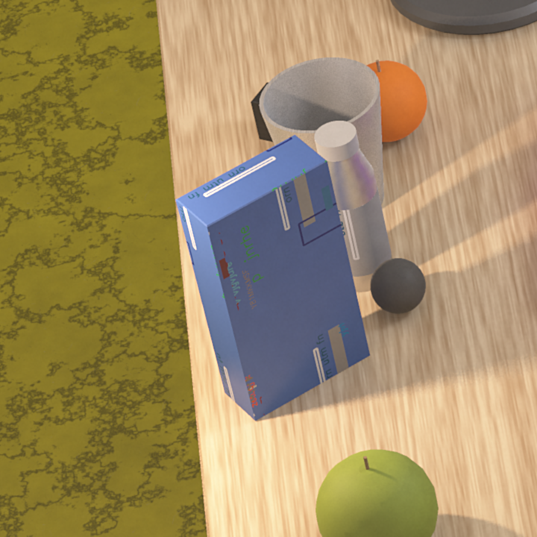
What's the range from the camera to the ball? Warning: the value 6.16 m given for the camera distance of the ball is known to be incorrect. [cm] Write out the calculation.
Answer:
Actual size ~ 3.9 cm
Opposite edges: (378, 266), (417, 304)
Size in the image = sqrt((417 - 378)**2 + (304 - 266)**2) = 54 px
Focal length ~ 4000 px
Depth = focal length * actual size / size in the image = 4000 * 3.9 / 54 = 288.9 cm
